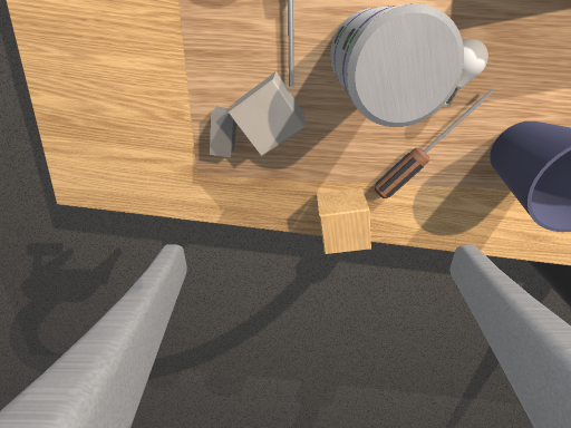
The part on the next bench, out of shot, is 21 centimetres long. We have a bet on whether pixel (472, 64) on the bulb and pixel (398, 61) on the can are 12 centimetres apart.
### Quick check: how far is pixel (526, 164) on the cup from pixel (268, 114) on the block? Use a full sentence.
The segment joining pixel (526, 164) on the cup and pixel (268, 114) on the block has a length of 21.5 centimetres.

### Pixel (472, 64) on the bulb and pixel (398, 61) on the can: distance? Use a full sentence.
The distance from pixel (472, 64) on the bulb to pixel (398, 61) on the can is 12.3 centimetres.

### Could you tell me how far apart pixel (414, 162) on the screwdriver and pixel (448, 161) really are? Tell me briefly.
Pixel (414, 162) on the screwdriver and pixel (448, 161) are 4.7 centimetres apart.

